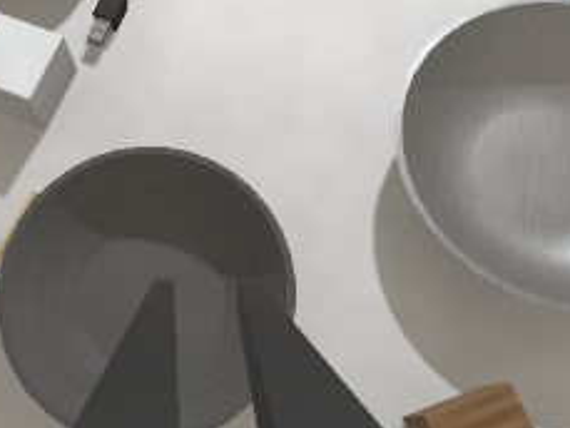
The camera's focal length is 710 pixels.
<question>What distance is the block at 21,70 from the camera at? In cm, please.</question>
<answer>Approximately 29.8 centimeters.</answer>
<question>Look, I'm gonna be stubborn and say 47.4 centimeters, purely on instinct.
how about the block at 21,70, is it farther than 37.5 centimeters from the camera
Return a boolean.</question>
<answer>False</answer>
